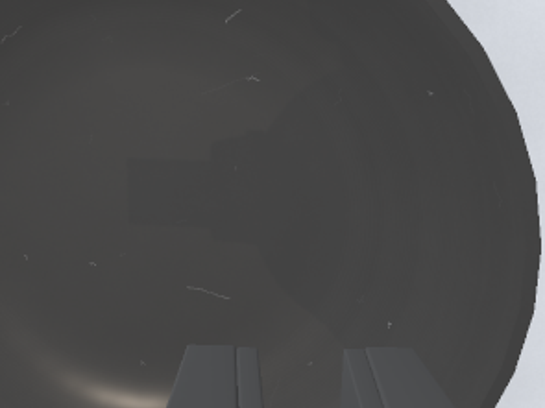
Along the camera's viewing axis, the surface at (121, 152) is 214 mm out.
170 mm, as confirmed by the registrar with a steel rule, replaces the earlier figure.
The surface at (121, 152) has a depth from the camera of 170 mm.
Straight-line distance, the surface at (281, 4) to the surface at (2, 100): 57 mm.
